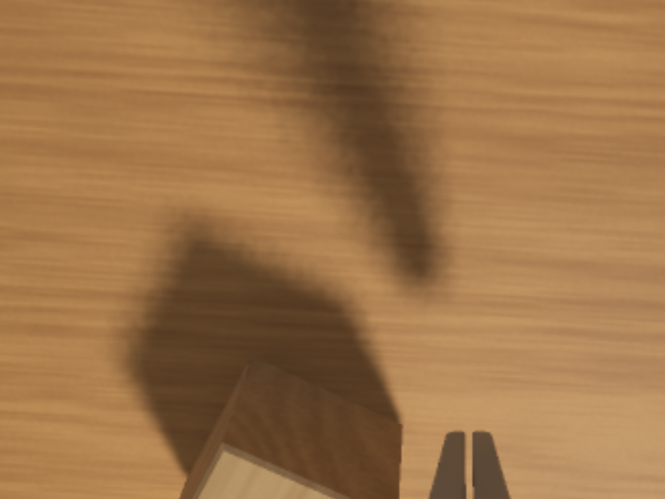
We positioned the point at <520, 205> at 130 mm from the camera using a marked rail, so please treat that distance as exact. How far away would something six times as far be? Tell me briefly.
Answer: It works out to 780 mm.
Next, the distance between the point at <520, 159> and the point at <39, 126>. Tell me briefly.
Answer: Straight line: 57 mm.
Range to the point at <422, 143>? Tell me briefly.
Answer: The depth is 128 mm.
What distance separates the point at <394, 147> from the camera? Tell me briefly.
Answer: The depth is 129 mm.
